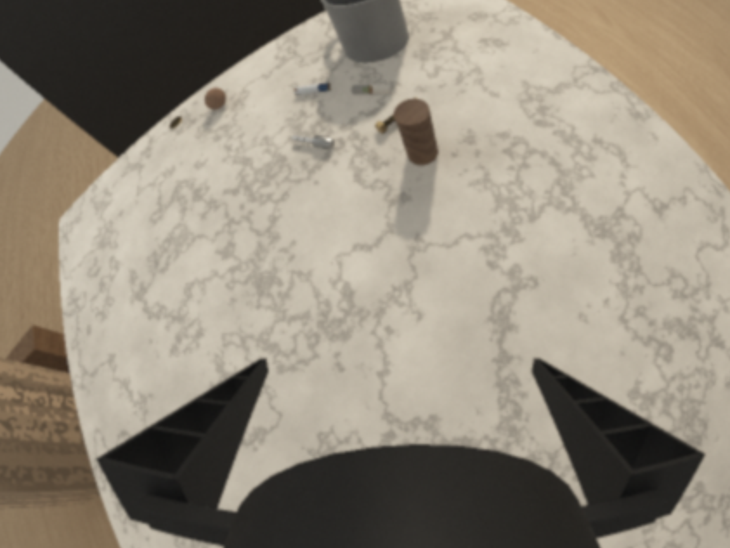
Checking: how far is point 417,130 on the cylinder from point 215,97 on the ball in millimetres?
It's about 294 millimeters.
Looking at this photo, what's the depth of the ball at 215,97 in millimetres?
Roughly 445 millimeters.
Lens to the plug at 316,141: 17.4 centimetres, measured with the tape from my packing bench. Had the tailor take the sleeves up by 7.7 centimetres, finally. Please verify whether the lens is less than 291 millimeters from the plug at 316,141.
Yep
